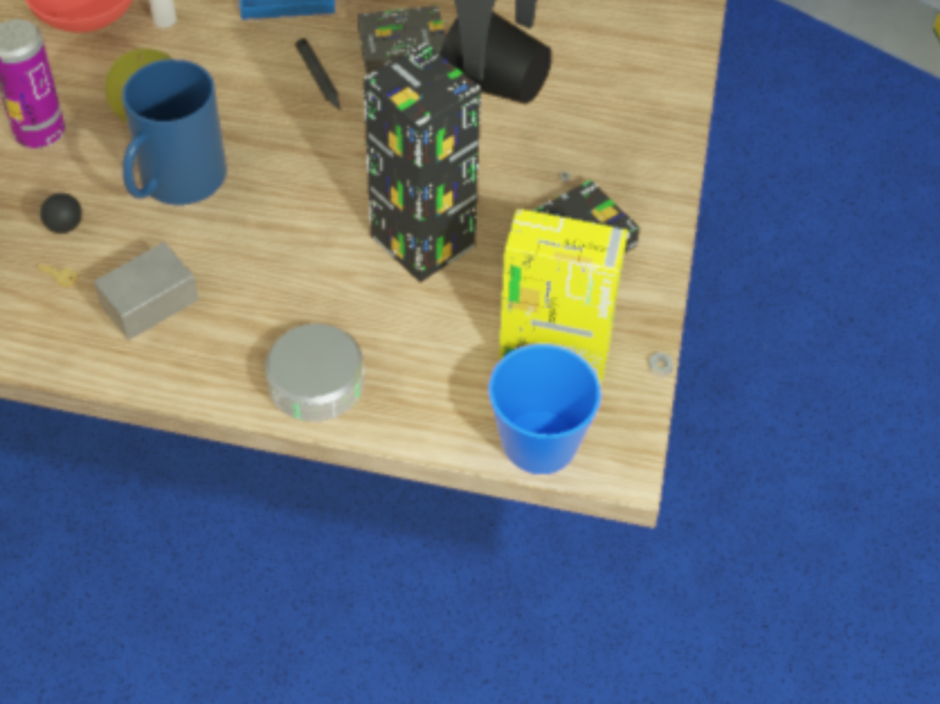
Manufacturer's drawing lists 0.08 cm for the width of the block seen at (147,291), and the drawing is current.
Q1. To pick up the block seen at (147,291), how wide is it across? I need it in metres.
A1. I think there's been a mix-up: it looks like 0.08m, not 0.08 cm.

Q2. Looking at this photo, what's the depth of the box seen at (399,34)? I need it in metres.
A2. 1.56m or so.

